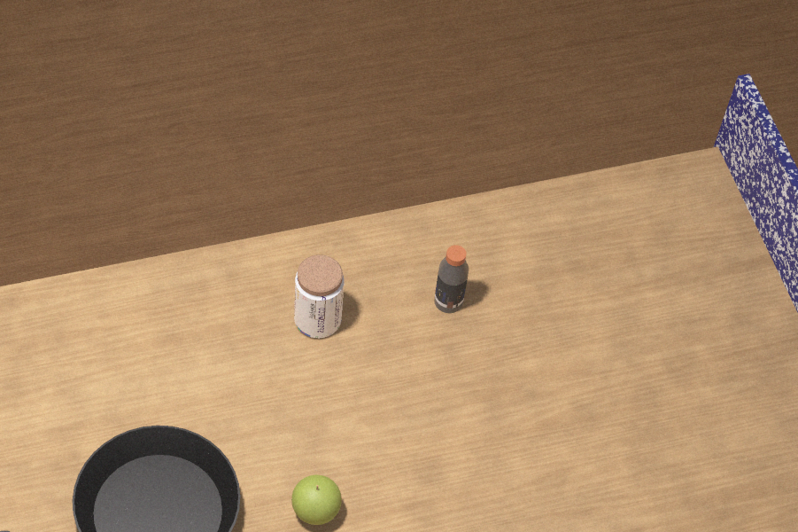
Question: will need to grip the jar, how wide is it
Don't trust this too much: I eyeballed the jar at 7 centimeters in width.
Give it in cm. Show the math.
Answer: Distance from the camera ~ 264.5 cm
Edges: (295, 295), (342, 296)
Span in the image = sqrt((342 - 295)**2 + (296 - 295)**2) = 47 px
Focal length ~ 1760 px
Actual span = distance from the camera * span in the image / focal length = 264.5 * 47 / 1760 = 7.1 cm
